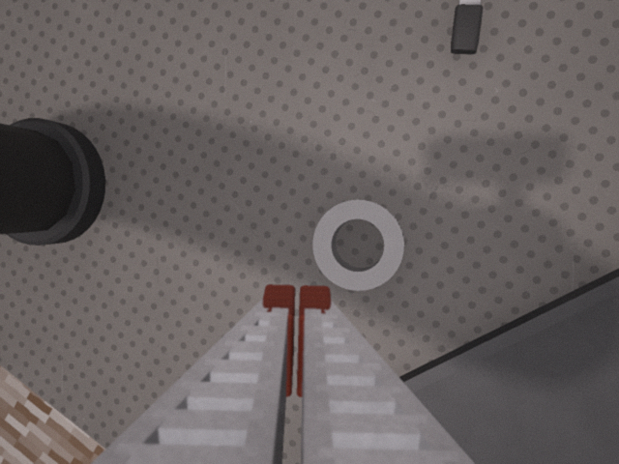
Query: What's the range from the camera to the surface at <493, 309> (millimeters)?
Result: 276 millimeters
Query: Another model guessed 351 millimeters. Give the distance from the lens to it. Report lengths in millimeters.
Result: 276 millimeters
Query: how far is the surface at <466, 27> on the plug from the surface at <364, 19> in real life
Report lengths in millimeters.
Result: 62 millimeters
